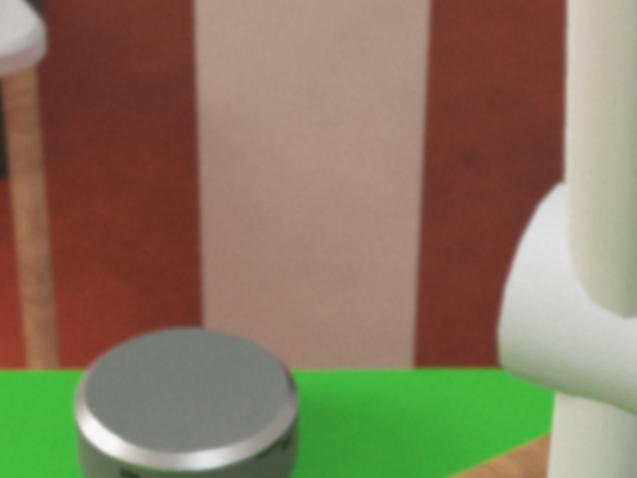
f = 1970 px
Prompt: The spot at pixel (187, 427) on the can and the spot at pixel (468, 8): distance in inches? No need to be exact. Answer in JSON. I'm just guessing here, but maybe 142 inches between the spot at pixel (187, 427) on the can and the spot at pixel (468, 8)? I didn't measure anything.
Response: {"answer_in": 78}

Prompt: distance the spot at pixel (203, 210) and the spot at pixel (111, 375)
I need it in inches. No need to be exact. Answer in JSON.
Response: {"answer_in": 40}

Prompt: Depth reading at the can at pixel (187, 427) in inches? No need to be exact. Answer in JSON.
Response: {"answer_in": 29}

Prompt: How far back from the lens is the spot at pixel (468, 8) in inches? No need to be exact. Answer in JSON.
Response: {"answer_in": 104}

